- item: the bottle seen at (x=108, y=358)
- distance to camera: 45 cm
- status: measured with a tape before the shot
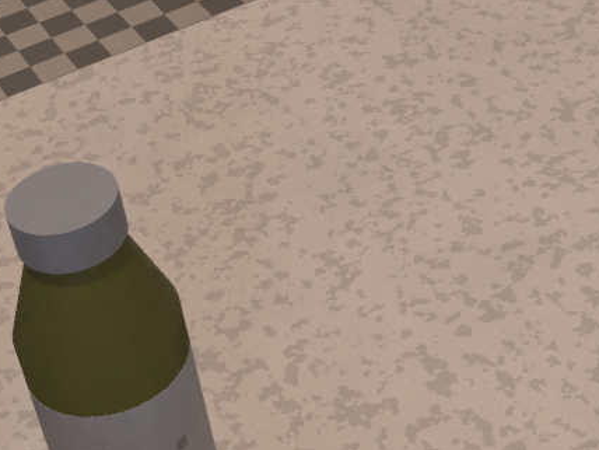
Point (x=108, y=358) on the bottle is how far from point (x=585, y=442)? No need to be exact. Around 20 cm.
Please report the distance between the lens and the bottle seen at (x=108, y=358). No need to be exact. 45 cm.
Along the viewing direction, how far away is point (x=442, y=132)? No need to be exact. Around 71 cm.
